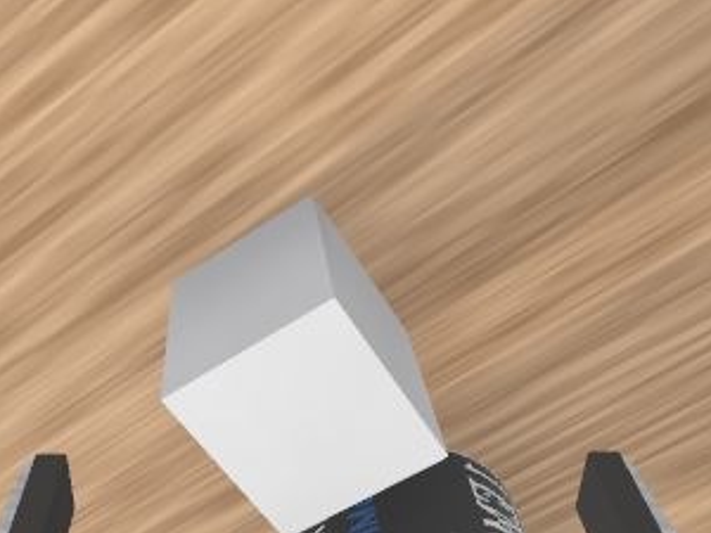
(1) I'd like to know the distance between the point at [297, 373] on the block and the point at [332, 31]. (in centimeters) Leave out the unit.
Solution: 8.1
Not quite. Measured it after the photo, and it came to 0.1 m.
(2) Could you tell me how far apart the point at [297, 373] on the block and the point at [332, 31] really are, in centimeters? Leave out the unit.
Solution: 10
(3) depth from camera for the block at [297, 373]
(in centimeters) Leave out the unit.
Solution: 23.6
